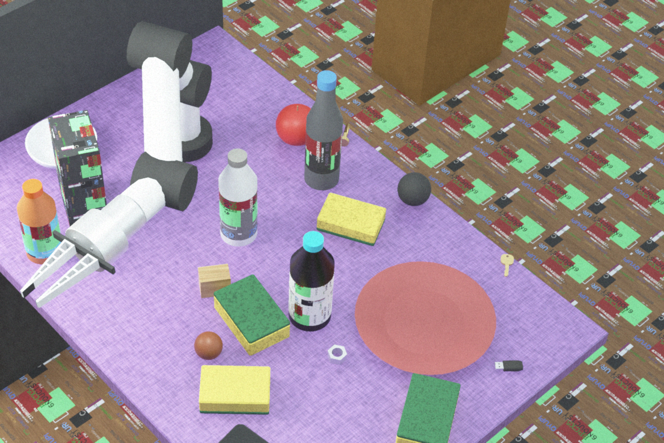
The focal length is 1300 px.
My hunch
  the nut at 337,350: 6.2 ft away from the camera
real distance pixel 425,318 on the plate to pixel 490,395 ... 0.5 ft
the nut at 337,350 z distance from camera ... 6.5 ft
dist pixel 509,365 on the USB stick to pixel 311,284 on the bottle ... 1.1 ft
